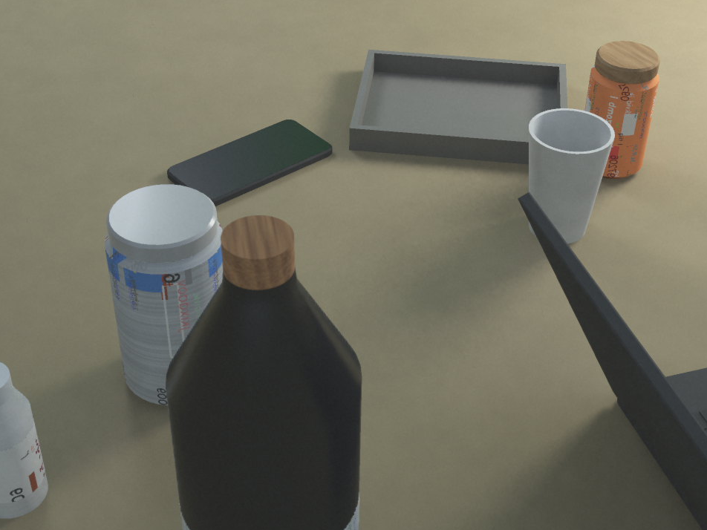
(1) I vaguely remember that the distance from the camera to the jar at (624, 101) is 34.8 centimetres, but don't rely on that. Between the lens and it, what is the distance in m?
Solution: 1.01
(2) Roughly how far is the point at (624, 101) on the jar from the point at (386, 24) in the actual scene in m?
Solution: 0.379
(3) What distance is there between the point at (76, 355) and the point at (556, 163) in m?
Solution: 0.403
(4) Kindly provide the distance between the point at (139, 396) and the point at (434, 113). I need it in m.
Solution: 0.463
